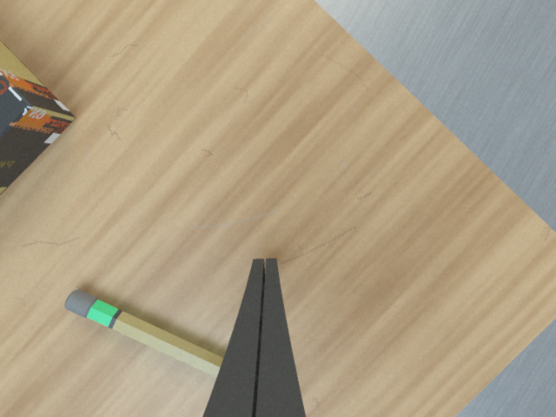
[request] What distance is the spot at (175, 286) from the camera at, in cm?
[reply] around 17.5cm
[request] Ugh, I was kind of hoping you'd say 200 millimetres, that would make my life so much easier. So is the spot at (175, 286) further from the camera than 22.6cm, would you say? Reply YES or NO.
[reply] NO
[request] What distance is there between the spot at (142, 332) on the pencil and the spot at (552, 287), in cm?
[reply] around 18.3cm
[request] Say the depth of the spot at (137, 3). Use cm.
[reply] around 16.5cm
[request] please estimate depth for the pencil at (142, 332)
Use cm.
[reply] around 16.8cm
